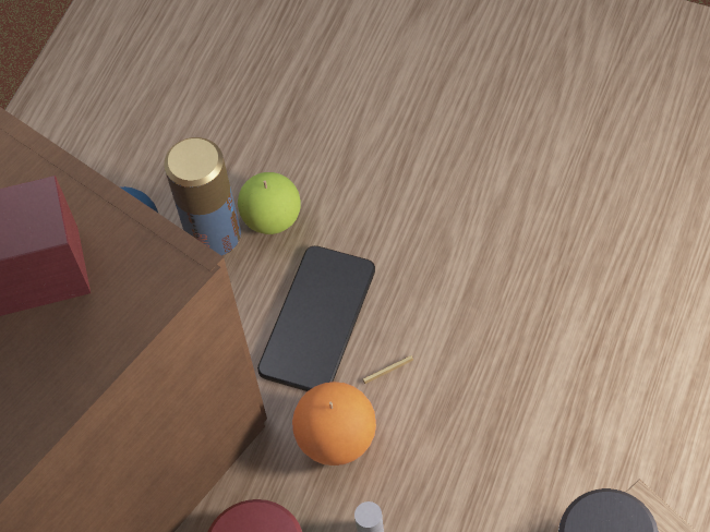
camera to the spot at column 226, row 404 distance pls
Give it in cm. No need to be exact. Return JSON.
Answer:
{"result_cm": 122}
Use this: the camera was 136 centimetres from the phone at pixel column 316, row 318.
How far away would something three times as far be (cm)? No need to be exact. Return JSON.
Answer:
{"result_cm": 408}
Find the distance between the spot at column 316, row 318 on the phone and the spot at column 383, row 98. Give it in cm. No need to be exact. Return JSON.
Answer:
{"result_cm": 27}
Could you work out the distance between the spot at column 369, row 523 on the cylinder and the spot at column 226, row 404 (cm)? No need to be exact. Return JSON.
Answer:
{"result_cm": 16}
